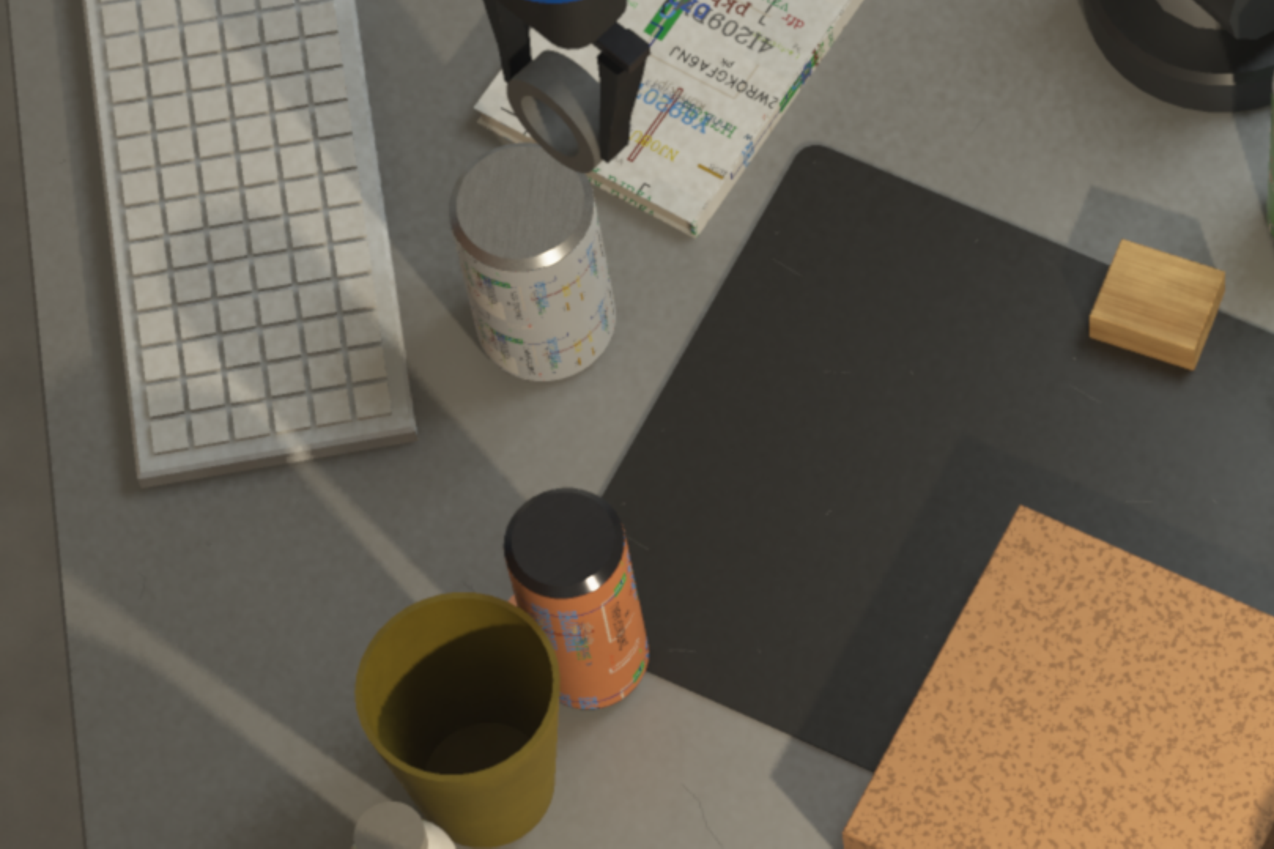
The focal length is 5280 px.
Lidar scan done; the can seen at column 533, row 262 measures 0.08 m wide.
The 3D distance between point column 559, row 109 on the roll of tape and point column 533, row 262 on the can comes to 0.34 m.
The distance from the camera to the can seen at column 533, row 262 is 2.96 m.
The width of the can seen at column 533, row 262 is 0.08 m.
